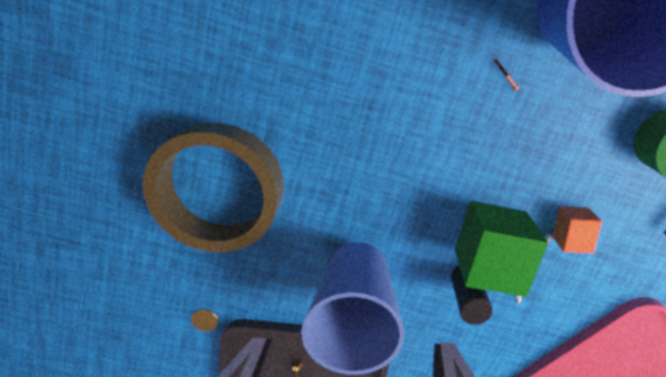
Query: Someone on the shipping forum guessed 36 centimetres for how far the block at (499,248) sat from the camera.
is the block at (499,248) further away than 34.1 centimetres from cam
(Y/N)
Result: N
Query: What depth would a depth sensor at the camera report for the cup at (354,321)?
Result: about 34.1 centimetres
